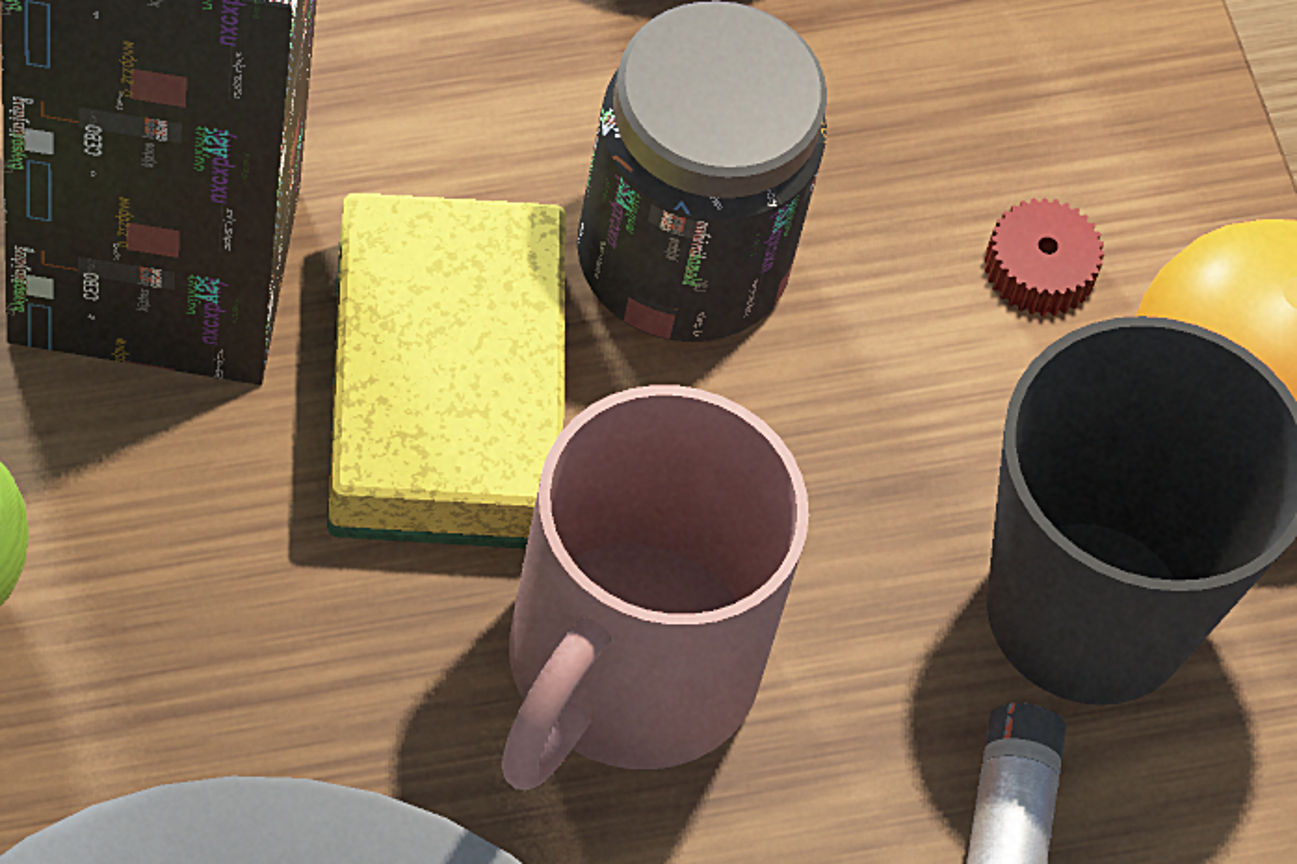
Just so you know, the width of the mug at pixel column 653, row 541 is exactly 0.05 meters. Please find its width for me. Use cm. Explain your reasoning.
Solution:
Physical size = 5.0 cm (as stated)
No estimate is needed, so the answer is 5.0 cm.
